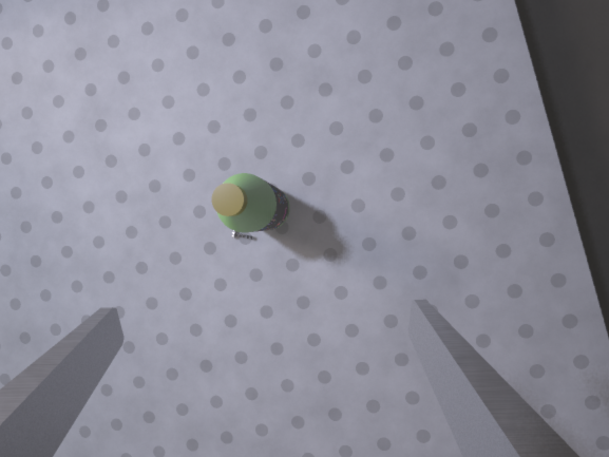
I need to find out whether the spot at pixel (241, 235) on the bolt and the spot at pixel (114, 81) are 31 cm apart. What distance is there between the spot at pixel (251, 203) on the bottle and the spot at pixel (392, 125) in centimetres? About 24.9 cm
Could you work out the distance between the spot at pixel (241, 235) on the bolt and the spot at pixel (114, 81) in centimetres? About 30 cm
